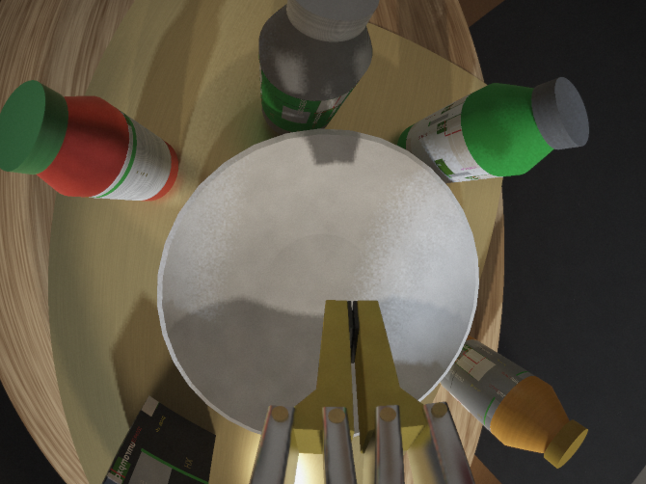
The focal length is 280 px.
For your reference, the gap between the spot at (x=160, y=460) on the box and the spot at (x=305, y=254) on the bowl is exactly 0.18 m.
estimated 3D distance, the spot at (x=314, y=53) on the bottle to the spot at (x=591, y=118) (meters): 0.53
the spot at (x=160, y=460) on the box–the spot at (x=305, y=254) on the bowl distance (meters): 0.18
